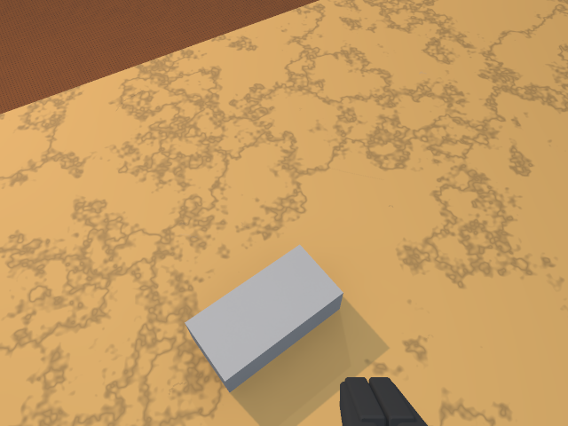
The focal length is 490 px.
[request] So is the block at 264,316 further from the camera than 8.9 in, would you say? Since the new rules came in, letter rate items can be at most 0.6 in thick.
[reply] Nope
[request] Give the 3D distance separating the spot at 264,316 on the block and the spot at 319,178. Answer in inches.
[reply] 3.3 in
